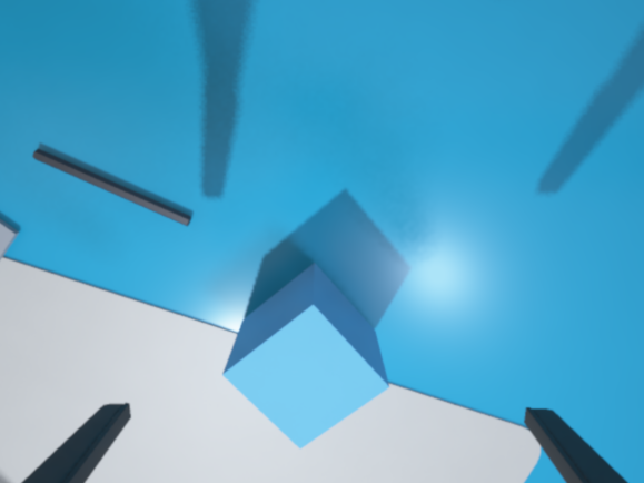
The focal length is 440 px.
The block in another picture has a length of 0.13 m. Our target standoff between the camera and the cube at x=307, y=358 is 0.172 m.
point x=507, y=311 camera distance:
0.17 m
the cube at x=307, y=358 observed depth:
0.133 m
